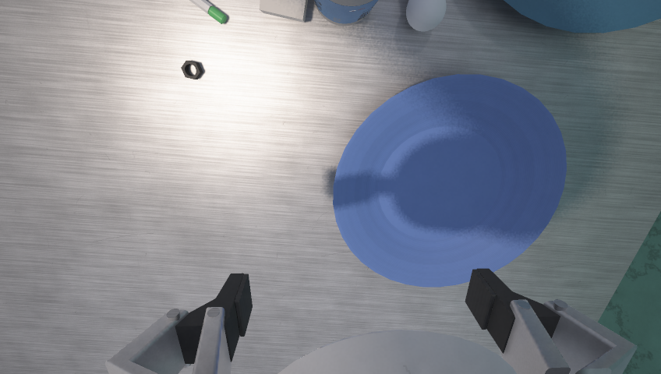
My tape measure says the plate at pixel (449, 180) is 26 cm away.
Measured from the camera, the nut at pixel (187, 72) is 23 cm away.
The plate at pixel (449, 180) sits 26 cm from the camera.
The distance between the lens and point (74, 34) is 22 cm.
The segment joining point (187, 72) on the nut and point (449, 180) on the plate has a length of 23 cm.
